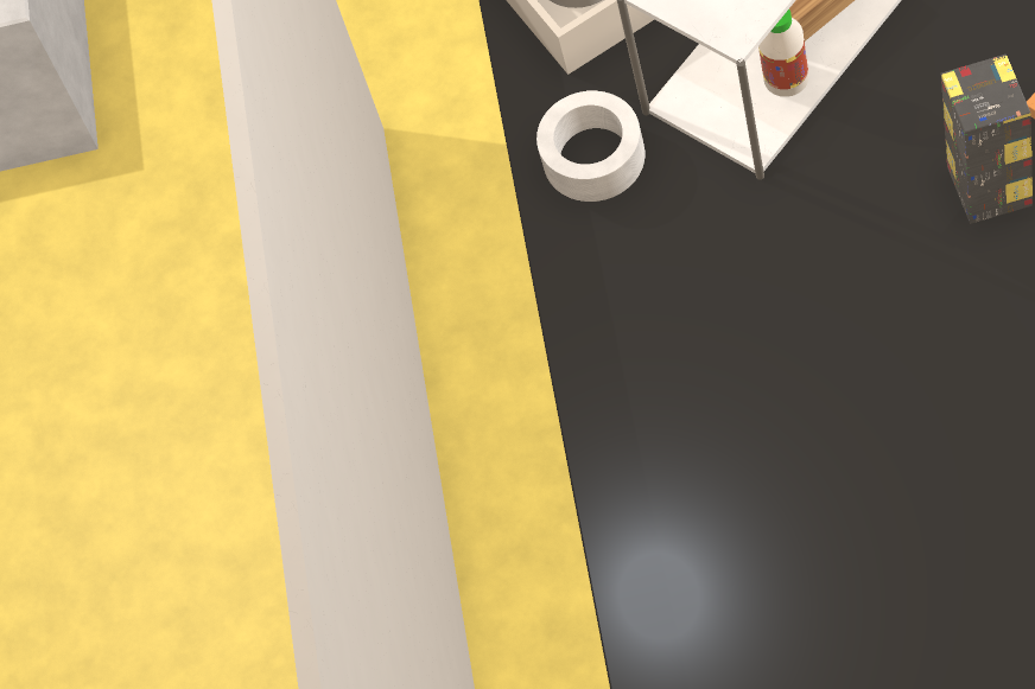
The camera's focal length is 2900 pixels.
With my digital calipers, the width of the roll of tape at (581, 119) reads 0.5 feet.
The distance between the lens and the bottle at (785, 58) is 14.3 feet.
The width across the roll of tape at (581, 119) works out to 0.5 feet.
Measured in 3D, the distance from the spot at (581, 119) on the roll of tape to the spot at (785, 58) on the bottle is 1.1 feet.
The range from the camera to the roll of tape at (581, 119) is 14.6 feet.
